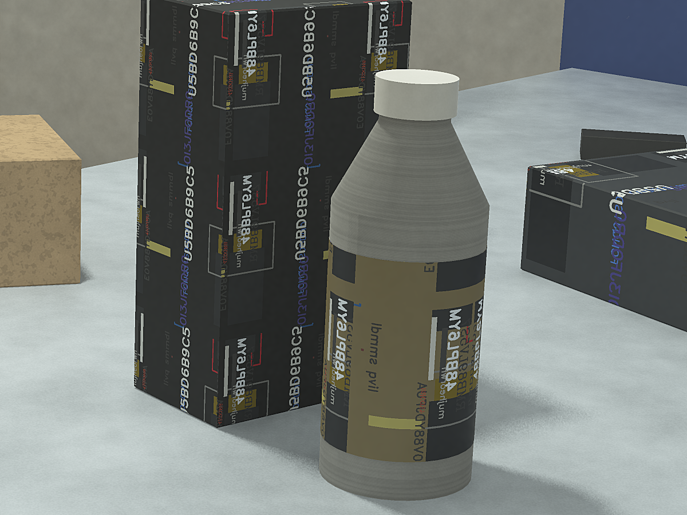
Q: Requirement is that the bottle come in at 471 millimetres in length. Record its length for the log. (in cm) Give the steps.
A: Distance ≈ 69.8 cm
Opposite edges: (393, 500), (417, 69)
Apparent size = √((417 − 393)² + (500 − 69)²) = 432 px
Focal length ≈ 1930 px
Actual size = distance × apparent size ÷ focal length = 69.8 × 432 ÷ 1930 = 15.6 cm
